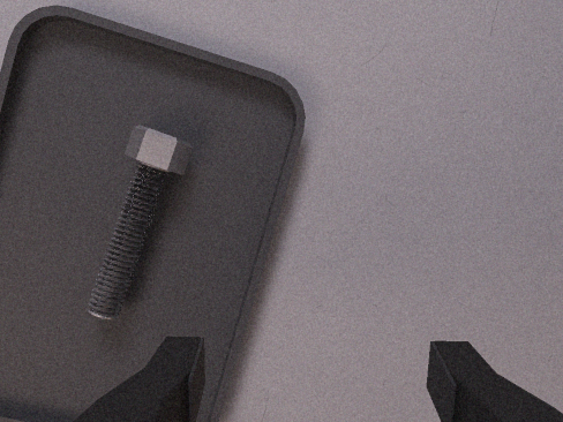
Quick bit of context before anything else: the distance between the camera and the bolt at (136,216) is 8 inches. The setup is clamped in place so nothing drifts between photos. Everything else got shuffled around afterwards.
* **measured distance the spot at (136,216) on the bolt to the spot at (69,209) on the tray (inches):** 1.1
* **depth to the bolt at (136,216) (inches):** 8
